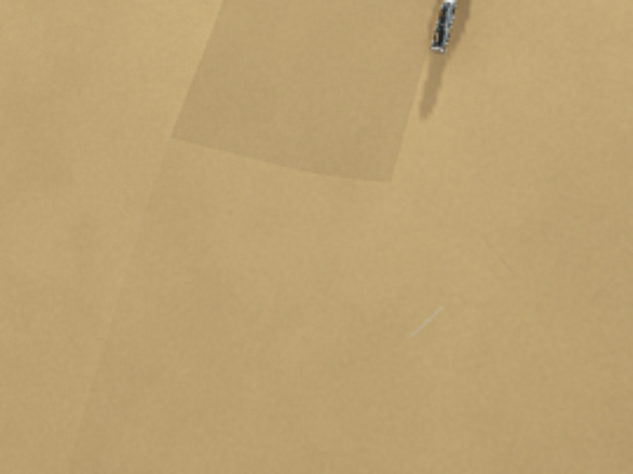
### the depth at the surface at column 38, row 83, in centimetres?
21.6 cm

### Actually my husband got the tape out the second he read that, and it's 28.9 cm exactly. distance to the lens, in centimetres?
28.9 cm

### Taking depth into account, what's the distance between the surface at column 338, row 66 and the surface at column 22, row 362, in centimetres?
11.6 cm

